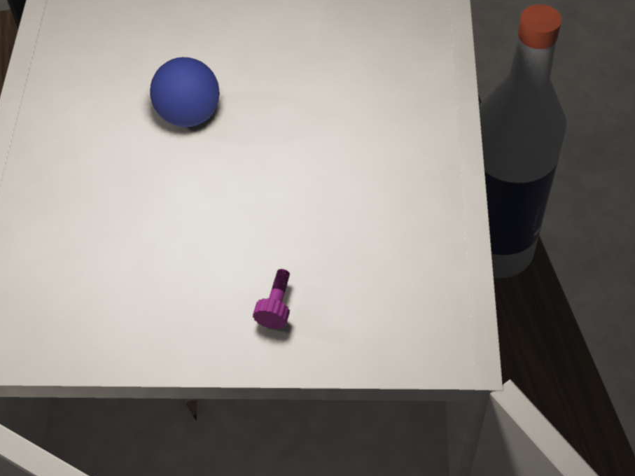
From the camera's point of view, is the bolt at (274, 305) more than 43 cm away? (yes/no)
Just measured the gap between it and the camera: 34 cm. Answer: No.
